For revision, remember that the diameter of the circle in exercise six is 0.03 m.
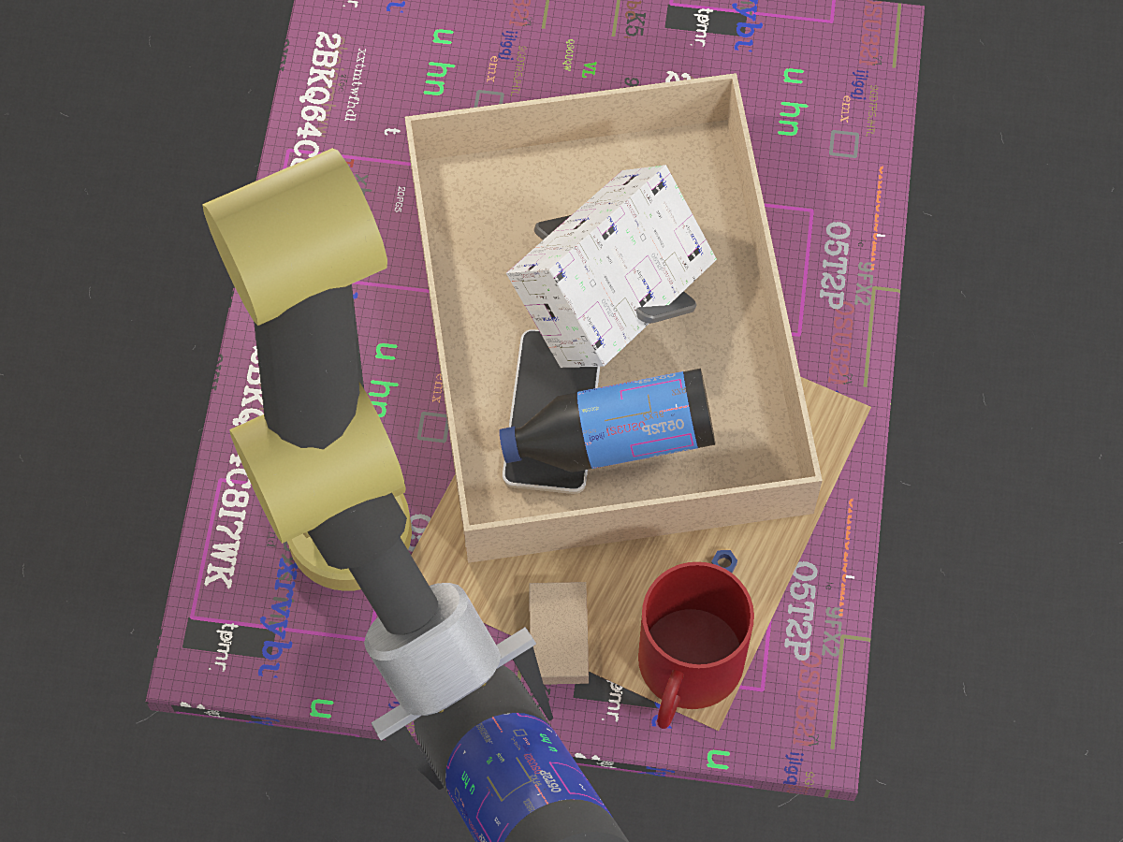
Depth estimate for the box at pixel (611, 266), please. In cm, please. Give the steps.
Physical size ≈ 10.2 cm
Edges: (570, 217), (648, 305)
Size in pixels = sqrt((648 - 570)^2 + (305 - 217)^2) = 118 px
Focal length ≈ 2370 px
Distance = focal length * physical size / size in pixels = 2370 * 10.2 / 118 = 204.9 cm
